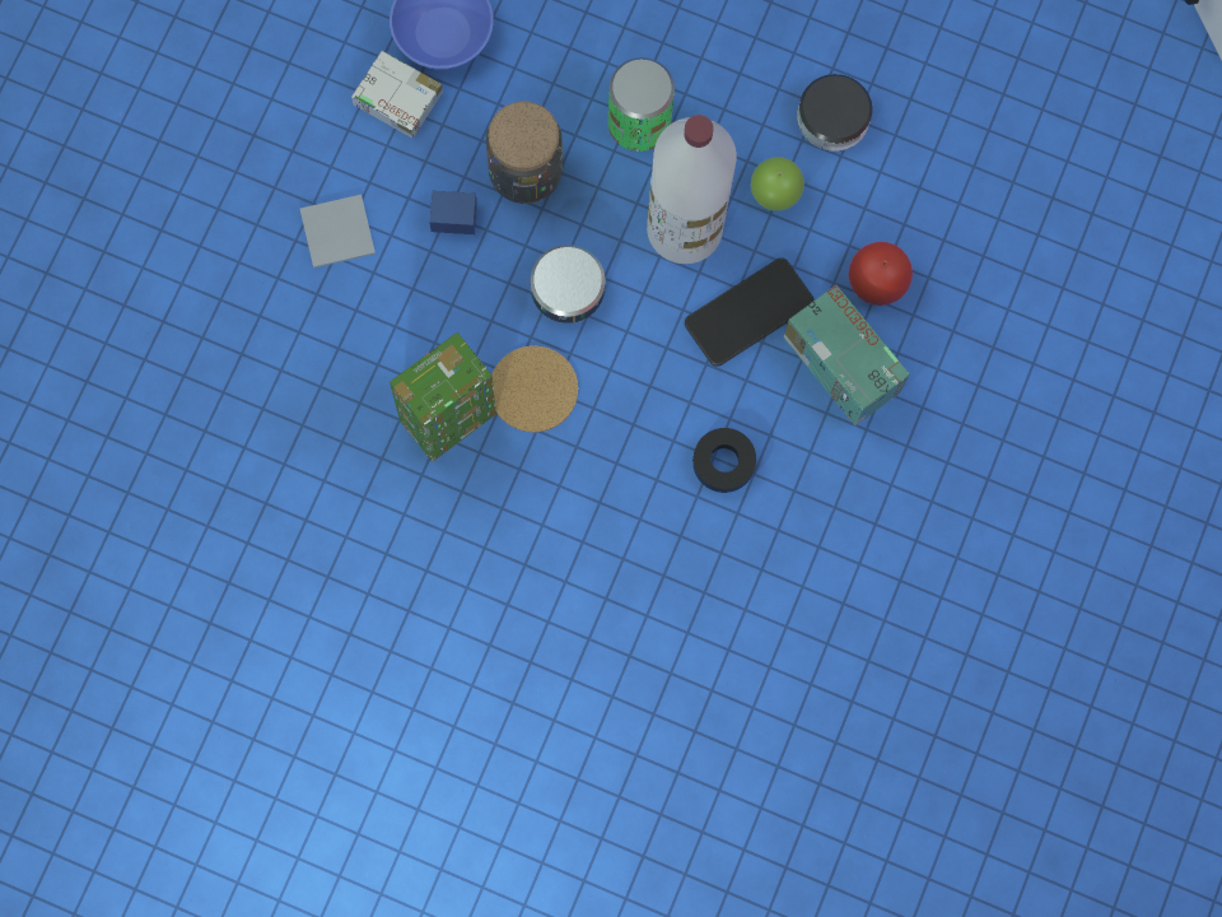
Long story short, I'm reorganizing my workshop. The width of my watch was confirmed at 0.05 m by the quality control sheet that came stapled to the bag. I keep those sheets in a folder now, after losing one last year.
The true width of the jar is 0.08 m.
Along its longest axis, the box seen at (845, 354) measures 0.14 m.
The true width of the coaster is 0.1 m.
